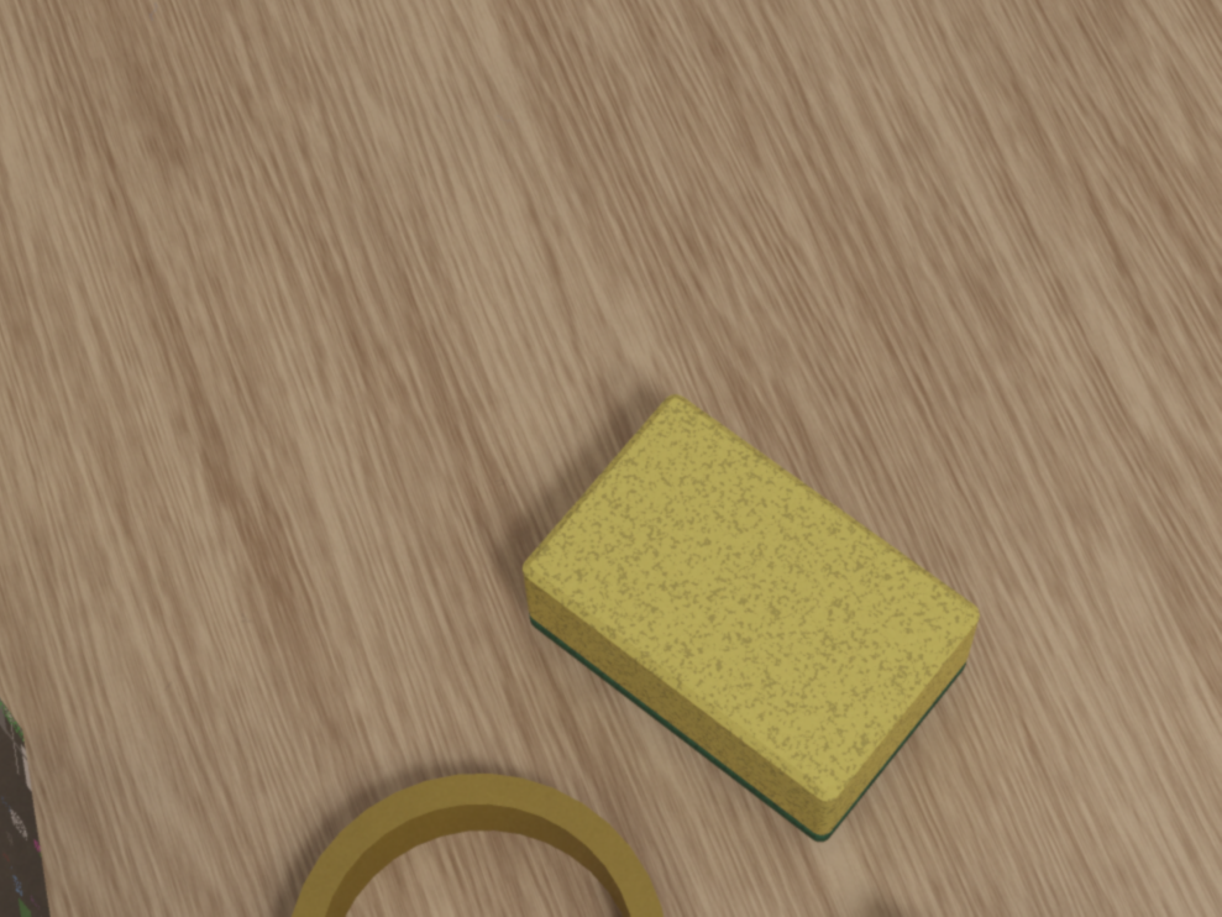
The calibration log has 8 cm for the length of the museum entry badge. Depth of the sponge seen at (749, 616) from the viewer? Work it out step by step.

Physical size ~ 9.8 cm
Edges: (588, 489), (910, 735)
Size in pixels = sqrt((910 - 588)**2 + (735 - 489)**2) = 405 px
Focal length ~ 2860 px
Depth = focal length * physical size / size in pixels = 2860 * 9.8 / 405 = 69.2 cm
